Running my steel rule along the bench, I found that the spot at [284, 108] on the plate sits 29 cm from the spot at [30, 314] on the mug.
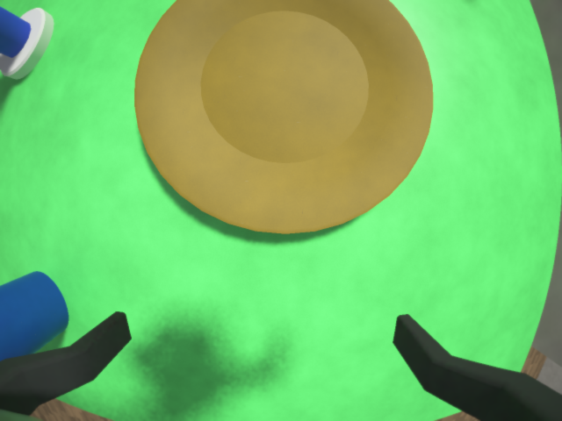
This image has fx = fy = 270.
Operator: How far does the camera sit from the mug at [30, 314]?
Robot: Depth: 16.1 cm.
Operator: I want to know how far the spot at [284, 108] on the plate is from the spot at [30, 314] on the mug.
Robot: Using the given value, 29 cm.
